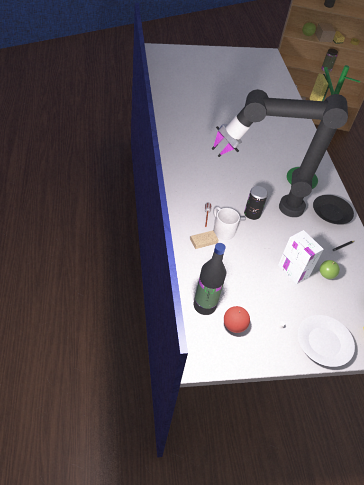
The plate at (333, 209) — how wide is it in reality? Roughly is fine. 16 centimetres
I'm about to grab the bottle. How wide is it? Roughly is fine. 7 centimetres
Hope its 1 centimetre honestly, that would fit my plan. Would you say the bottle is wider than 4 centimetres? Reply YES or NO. YES
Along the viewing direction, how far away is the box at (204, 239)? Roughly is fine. 171 centimetres
